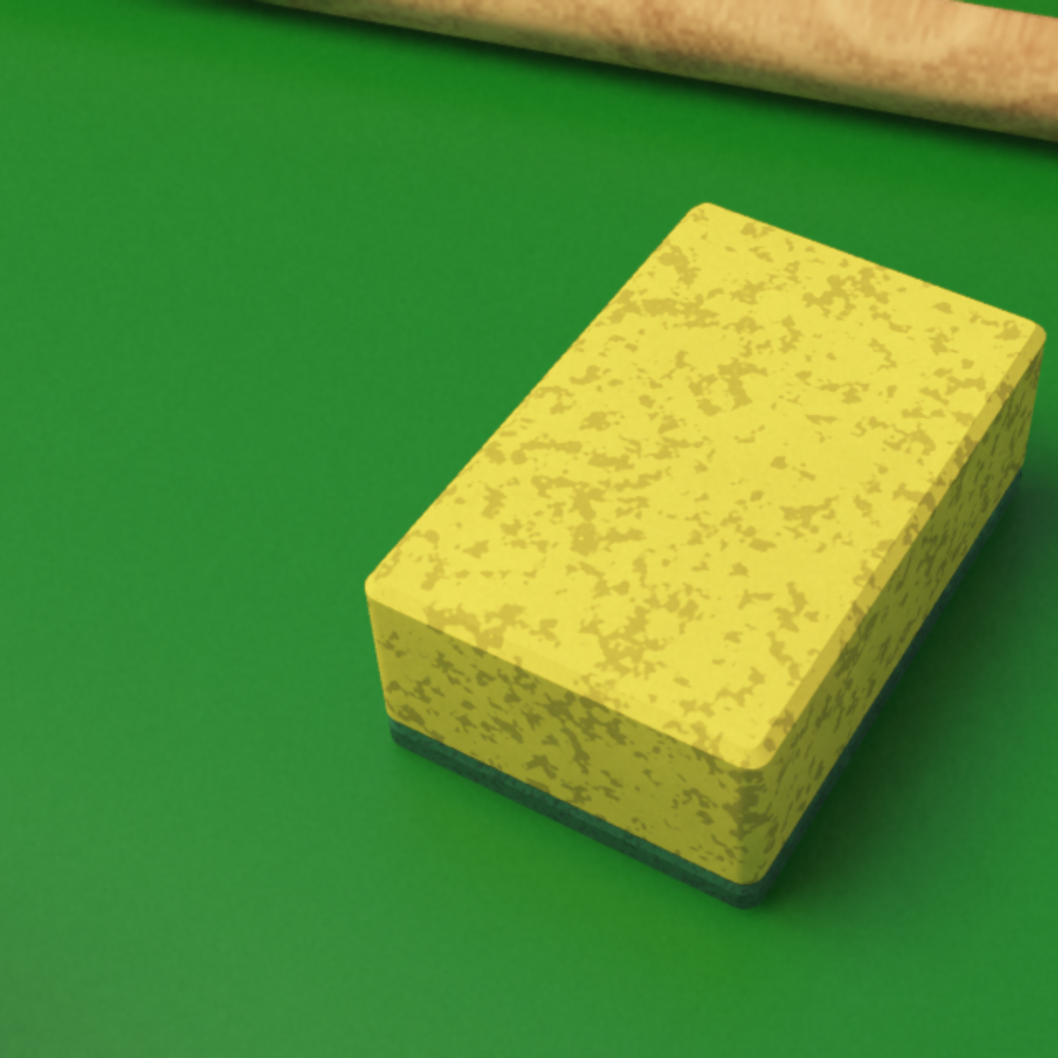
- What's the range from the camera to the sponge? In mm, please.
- 315 mm.
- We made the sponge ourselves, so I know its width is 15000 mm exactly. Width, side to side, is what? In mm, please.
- I think there's been a mix-up: it looks like 77 mm, not 15000 mm.
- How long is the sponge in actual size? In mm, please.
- 110 mm.
